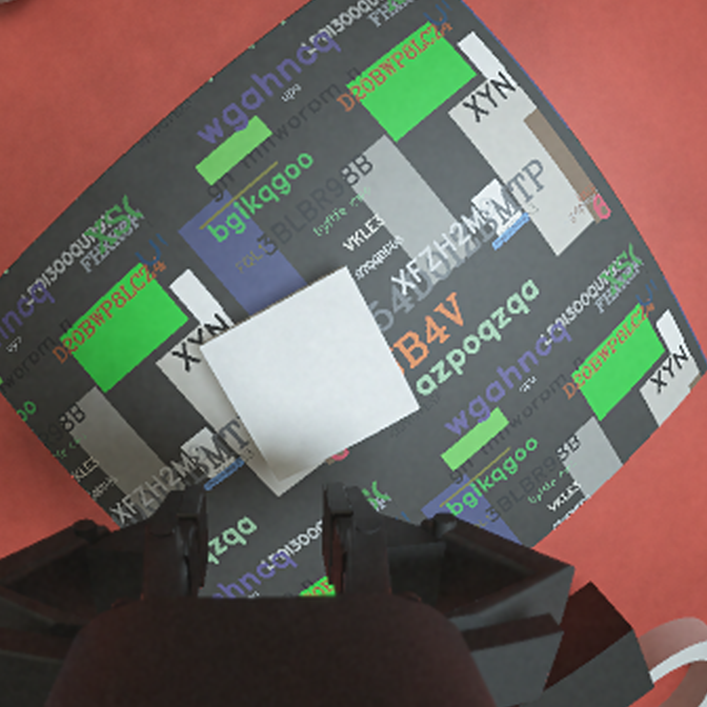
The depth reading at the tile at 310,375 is 0.15 m.
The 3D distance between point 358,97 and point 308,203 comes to 0.04 m.
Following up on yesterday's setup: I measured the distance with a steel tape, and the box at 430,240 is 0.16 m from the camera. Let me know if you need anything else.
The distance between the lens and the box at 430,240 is 0.16 m.
